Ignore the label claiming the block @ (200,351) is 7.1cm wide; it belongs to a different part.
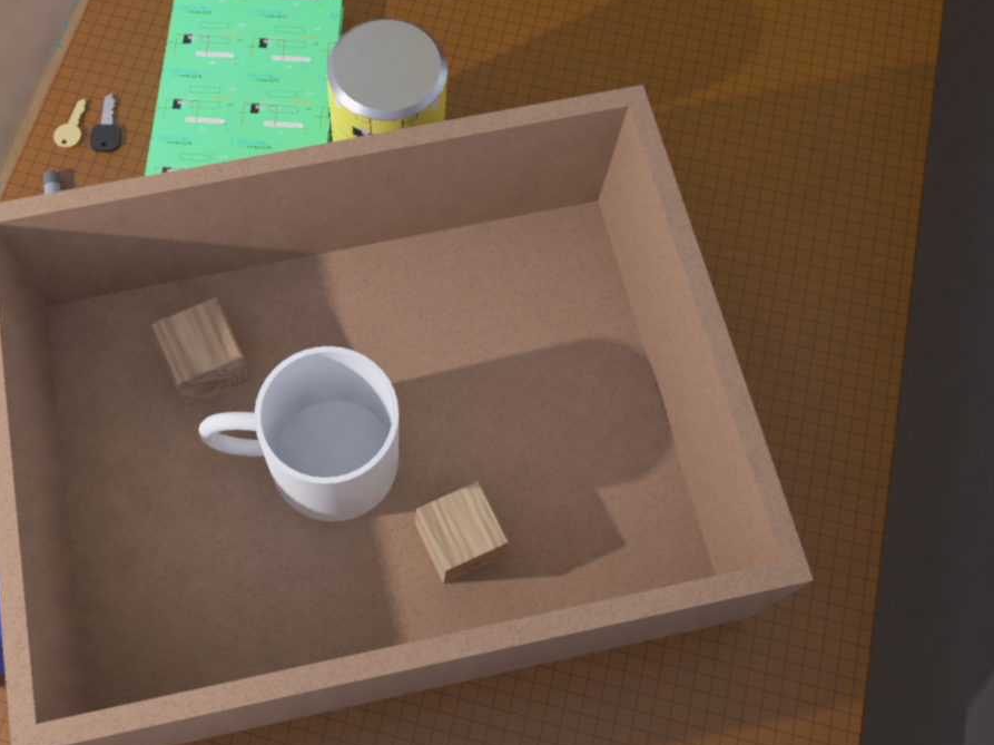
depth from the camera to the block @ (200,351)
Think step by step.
Actual size ~ 4.3 cm
Opposite edges: (167, 365), (233, 337)
Size in the image = sqrt((233 - 167)**2 + (365 - 337)**2) = 72 px
Focal length ~ 1200 px
Distance from the camera = focal length * actual size / size in the image = 1200 * 4.3 / 72 = 71.7 cm
